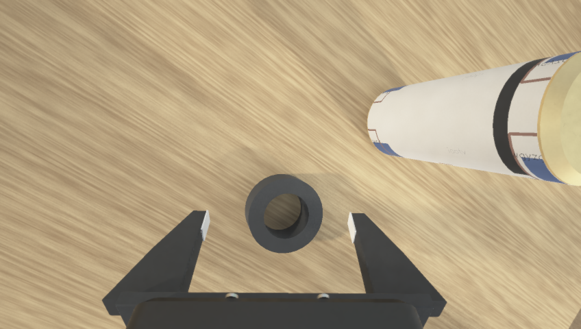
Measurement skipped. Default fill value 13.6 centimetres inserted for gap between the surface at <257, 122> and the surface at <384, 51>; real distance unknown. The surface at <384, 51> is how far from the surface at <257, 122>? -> ~11.3 centimetres
